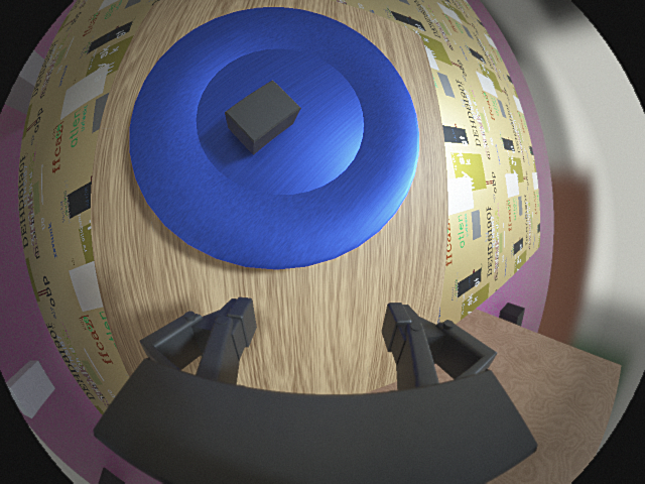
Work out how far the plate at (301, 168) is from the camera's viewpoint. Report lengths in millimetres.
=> 145 mm.
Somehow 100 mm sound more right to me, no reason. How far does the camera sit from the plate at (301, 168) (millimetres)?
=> 145 mm.
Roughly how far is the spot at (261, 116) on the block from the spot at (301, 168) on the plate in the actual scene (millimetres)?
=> 48 mm.
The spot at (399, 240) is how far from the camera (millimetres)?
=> 183 mm.
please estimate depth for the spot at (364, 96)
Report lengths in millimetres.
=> 152 mm.
